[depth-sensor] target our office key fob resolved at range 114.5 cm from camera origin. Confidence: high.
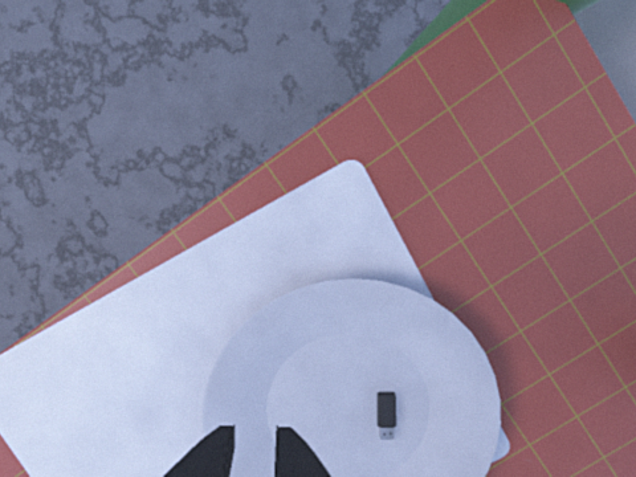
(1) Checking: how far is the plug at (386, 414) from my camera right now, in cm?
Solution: Approx. 38.3 cm
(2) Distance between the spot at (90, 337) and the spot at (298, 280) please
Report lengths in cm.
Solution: Approx. 19 cm
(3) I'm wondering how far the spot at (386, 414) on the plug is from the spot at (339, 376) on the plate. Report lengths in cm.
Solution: Approx. 5.1 cm
